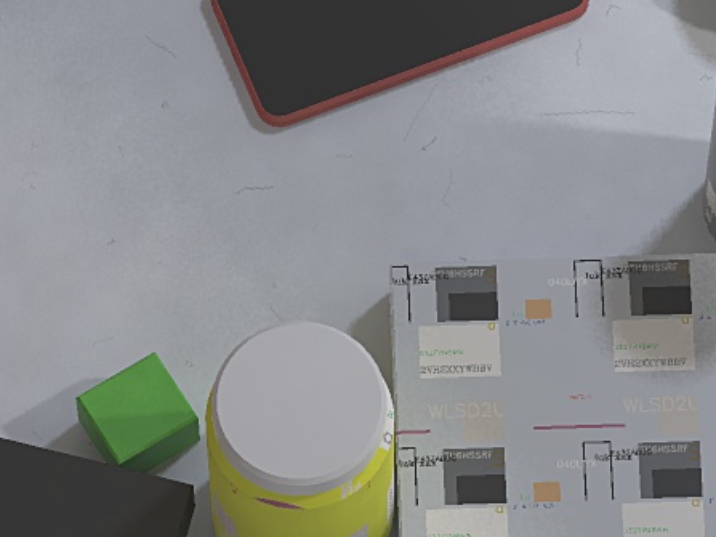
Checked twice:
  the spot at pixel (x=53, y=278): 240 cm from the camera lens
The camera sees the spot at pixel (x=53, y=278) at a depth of 240 cm.
